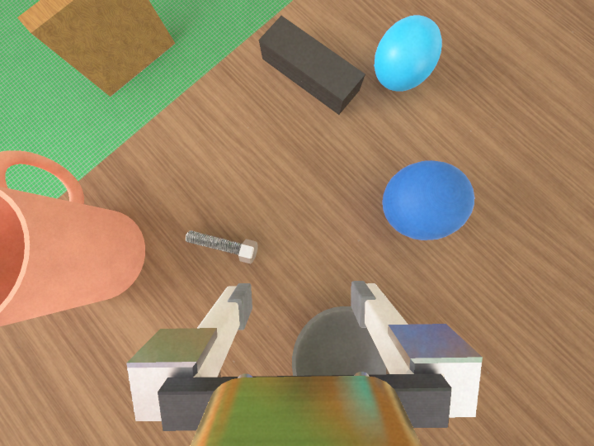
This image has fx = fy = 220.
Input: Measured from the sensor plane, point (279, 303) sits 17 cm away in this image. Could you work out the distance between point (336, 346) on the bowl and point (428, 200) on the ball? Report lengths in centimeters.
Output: 11.9
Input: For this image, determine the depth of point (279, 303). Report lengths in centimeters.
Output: 17
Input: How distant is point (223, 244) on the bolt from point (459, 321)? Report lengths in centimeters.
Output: 18.7
